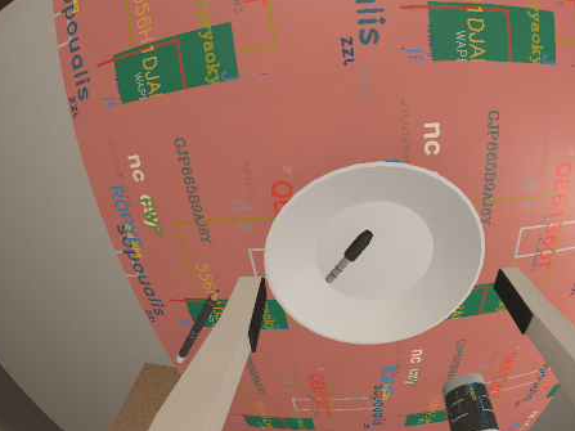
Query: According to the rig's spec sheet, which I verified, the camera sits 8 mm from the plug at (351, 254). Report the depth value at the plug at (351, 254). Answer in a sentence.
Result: Roughly 245 mm. The 8 mm figure must have the wrong number or unit.
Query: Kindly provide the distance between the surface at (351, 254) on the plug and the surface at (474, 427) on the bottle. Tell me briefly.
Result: Straight line: 244 mm.
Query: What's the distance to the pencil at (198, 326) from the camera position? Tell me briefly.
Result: It's roughly 320 mm from the lens.
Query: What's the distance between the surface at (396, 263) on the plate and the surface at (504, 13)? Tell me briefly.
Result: Approximately 208 mm.
